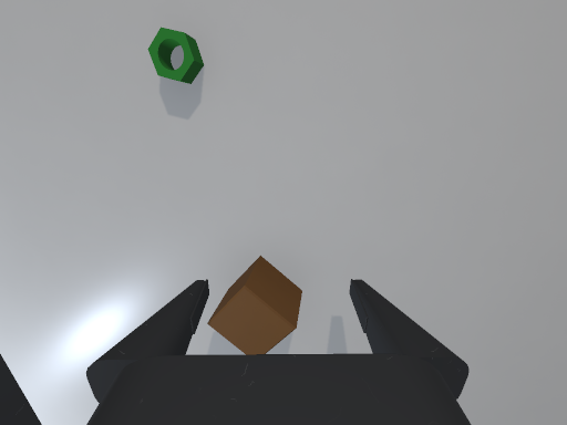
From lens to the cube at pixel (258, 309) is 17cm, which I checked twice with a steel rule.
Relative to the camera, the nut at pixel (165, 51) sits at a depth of 16.7cm.
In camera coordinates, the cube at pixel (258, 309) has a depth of 17cm.
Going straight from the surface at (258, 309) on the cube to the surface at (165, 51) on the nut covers 17.4cm.
